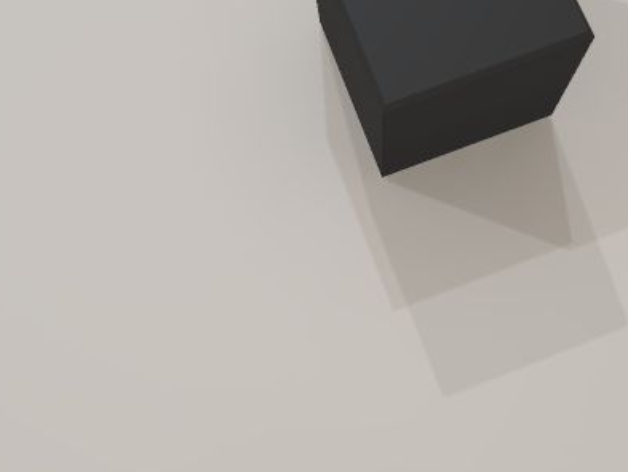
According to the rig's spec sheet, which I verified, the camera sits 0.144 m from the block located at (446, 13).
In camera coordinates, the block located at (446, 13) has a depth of 0.144 m.
